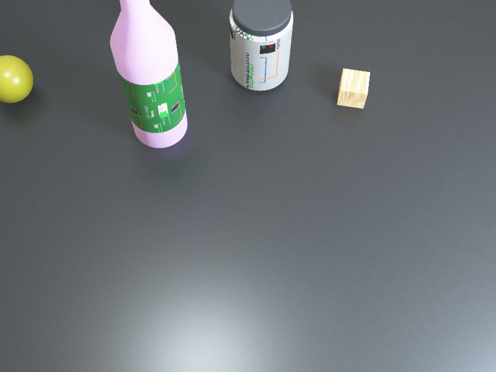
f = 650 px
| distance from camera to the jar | 84.9cm |
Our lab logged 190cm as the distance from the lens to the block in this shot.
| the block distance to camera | 190cm |
